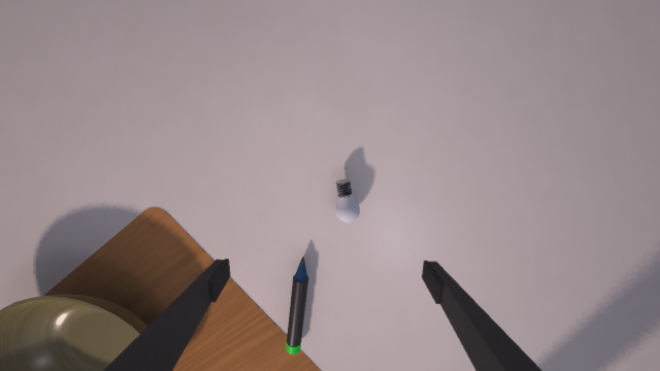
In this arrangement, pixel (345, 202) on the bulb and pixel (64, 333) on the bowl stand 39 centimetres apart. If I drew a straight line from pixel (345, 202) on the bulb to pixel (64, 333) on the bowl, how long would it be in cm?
39 centimetres
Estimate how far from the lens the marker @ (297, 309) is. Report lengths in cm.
31.5 centimetres
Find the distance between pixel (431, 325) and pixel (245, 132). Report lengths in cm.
31.3 centimetres
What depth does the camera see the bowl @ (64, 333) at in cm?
34.4 centimetres
